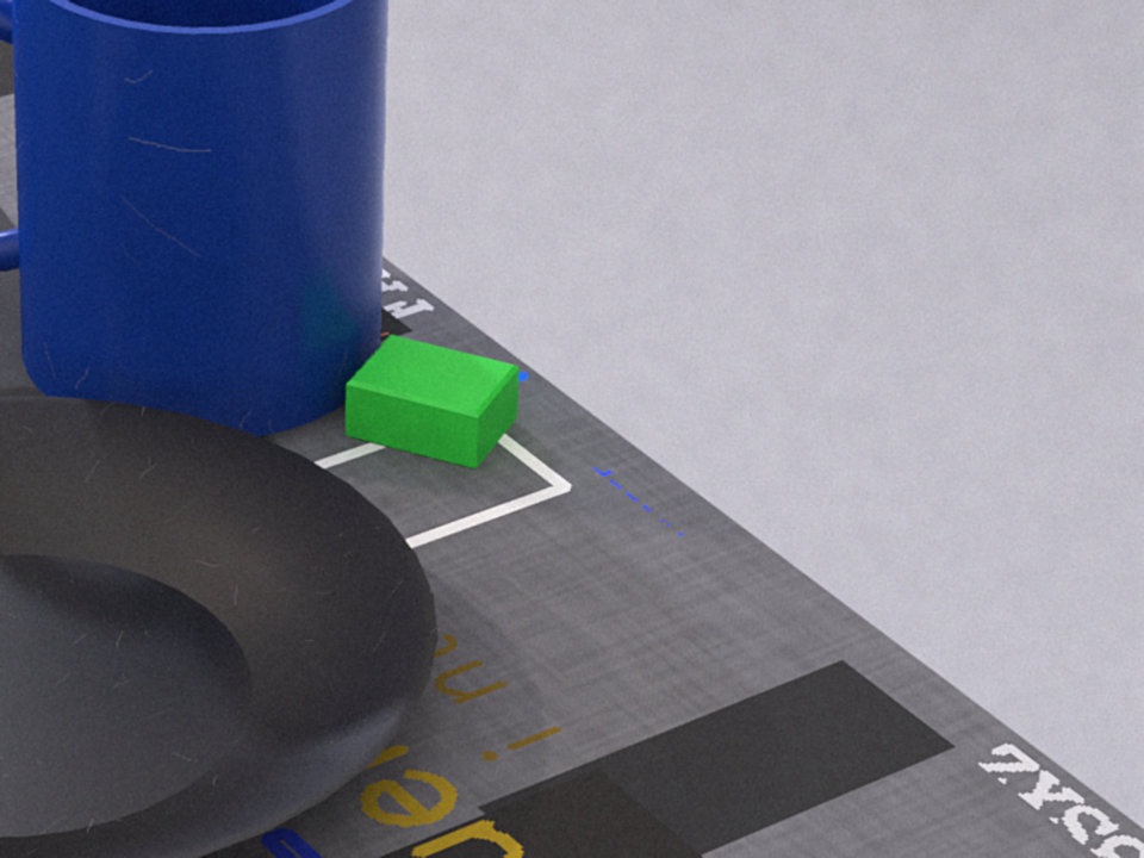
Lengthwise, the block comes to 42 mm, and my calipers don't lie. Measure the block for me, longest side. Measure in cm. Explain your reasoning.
Actual size = 4.2 cm, as given
There's nothing to calculate: the length is 4.2 cm.
